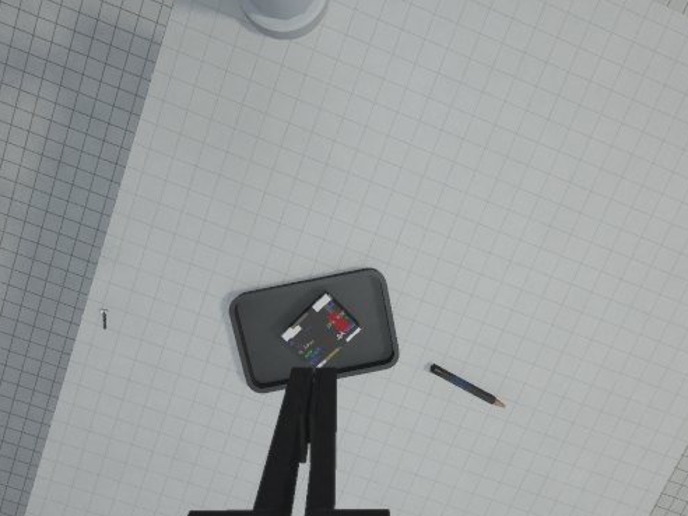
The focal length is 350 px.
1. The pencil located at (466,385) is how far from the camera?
Close to 389 mm.
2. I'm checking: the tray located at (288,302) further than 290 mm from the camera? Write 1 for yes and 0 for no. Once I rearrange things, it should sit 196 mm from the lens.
1
